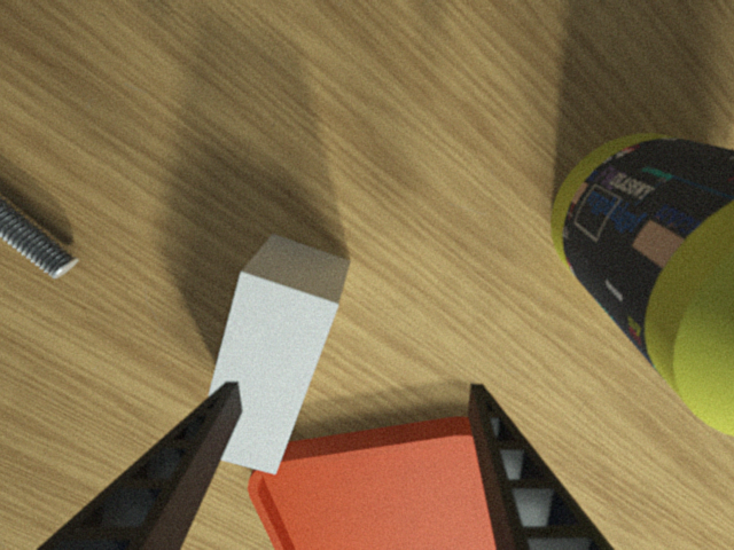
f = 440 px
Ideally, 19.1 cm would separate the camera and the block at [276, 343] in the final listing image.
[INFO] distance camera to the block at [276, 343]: 16.1 cm
